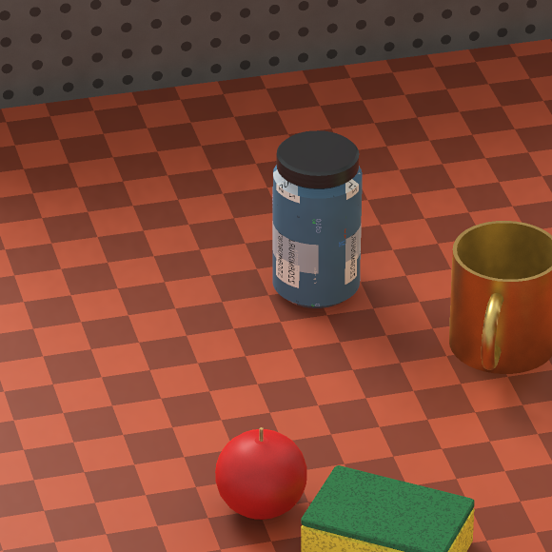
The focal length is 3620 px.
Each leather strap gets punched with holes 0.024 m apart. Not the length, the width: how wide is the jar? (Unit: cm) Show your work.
Distance from the camera ≈ 266.9 cm
Opposite edges: (273, 218), (361, 220)
Size in the image = √((361 − 273)² + (220 − 218)²) = 88 px
True size = distance from the camera × size in the image / focal length = 266.9 × 88 / 3620 = 6.5 cm
